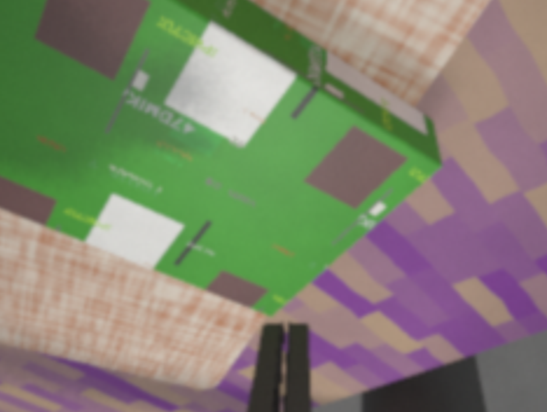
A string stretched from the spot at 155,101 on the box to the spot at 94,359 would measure 23cm.
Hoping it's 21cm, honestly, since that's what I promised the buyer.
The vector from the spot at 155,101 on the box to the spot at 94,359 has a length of 23cm.
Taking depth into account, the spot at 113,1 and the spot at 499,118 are 14cm apart.
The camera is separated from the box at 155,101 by 16cm.
